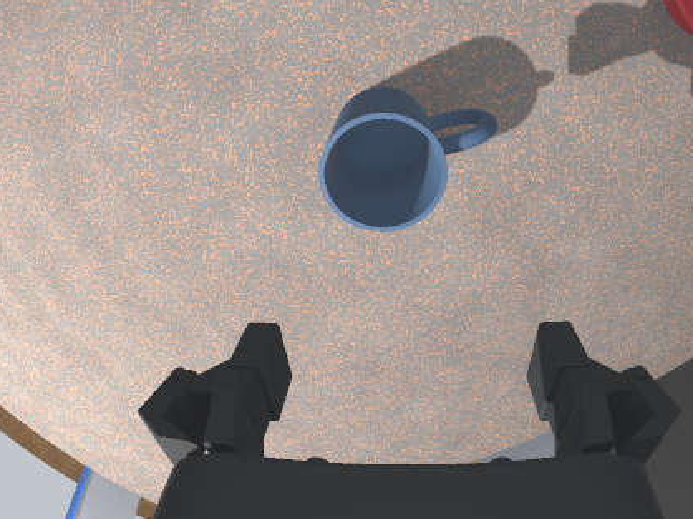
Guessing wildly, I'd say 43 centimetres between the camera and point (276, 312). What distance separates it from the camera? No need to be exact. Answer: 36 centimetres
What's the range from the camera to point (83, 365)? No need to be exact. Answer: 45 centimetres
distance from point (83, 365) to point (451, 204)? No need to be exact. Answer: 51 centimetres
